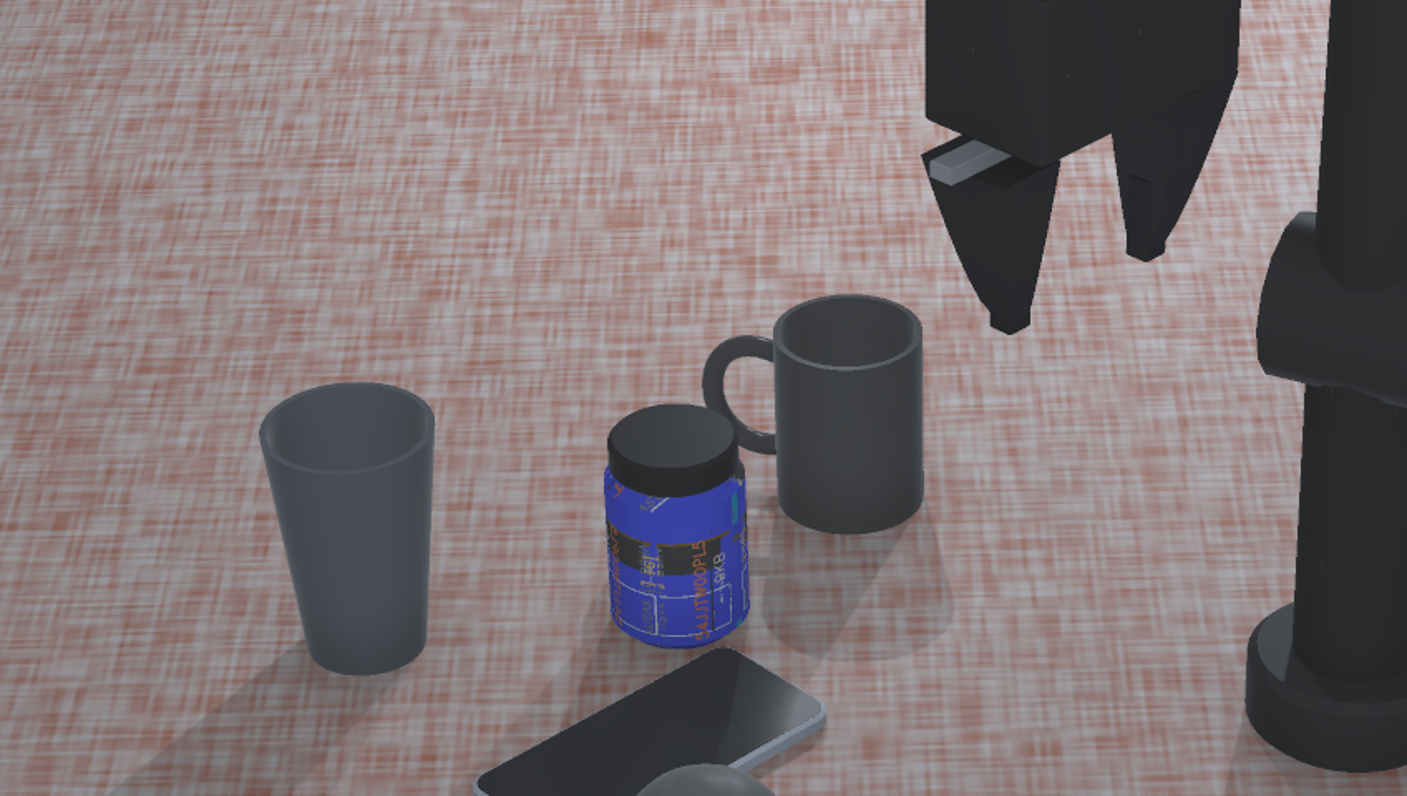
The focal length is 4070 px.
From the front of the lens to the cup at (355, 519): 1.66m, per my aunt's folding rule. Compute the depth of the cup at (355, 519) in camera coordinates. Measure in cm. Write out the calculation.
Depth = 166.0 cm (as stated)
Answer: 166.0 cm
